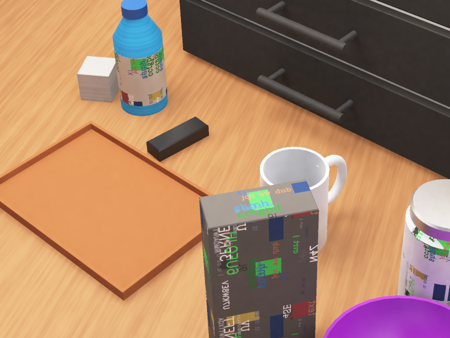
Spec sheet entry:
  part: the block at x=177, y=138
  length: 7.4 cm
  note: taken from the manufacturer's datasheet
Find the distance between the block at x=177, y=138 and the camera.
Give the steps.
Actual span = 7.4 cm (given)
Edges: (149, 153), (206, 124)
Span in pixels = √((206 - 149)² + (153 - 124)²) = 64 px
Focal length ≈ 920 px
Depth = focal length · actual span / span in pixels = 920 · 7.4 / 64 = 106.4 cm
